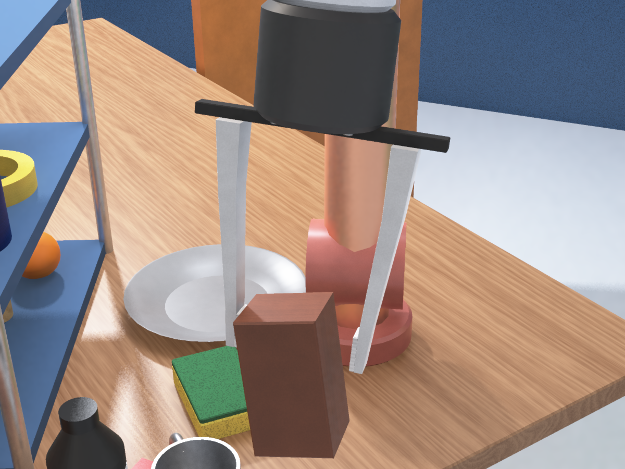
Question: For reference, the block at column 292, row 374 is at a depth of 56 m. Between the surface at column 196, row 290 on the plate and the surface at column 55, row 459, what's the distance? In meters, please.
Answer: 0.44 m

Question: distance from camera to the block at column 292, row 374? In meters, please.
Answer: About 0.452 m, going by the photo. Is 56 m a typo?

